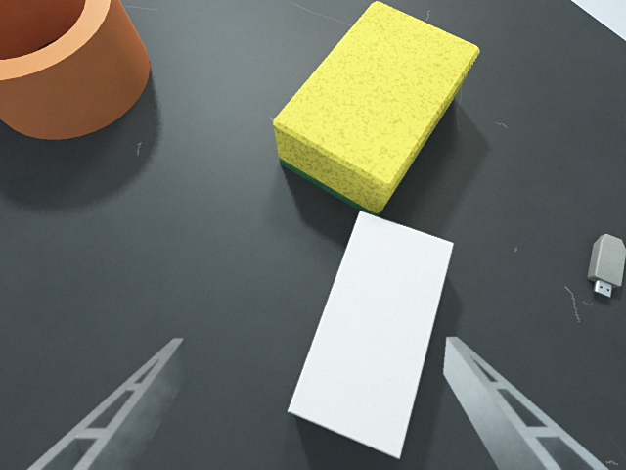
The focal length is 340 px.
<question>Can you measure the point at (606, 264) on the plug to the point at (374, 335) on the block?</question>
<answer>As the crow flies, the point at (606, 264) on the plug to the point at (374, 335) on the block is 13.6 cm.</answer>
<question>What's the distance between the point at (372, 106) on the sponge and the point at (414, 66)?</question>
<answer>Going straight from the point at (372, 106) on the sponge to the point at (414, 66) covers 3.6 cm.</answer>
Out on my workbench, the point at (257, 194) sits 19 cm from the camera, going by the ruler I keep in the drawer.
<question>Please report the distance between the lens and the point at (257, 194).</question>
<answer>The depth of the point at (257, 194) is 19 cm.</answer>
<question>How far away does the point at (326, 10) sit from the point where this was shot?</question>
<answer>The point at (326, 10) is at a depth of 23.9 cm.</answer>
